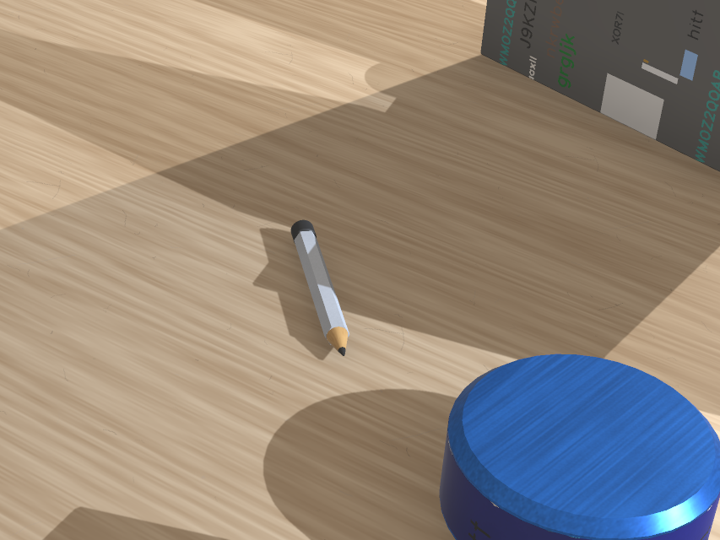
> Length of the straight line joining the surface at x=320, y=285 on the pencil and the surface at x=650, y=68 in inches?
Around 8.6 inches.
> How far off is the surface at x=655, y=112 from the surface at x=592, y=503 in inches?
I'd say 12 inches.
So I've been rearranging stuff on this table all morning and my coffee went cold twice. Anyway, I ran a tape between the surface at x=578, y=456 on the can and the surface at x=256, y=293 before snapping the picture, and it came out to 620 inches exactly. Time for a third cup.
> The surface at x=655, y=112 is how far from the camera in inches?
I'd estimate 26.1 inches.
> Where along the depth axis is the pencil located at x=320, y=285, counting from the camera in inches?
Around 21 inches.
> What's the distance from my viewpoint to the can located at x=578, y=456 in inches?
16.6 inches from the camera.
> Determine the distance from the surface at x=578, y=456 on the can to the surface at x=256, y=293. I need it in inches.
About 6.6 inches, going by the photo. Is 620 inches a typo?
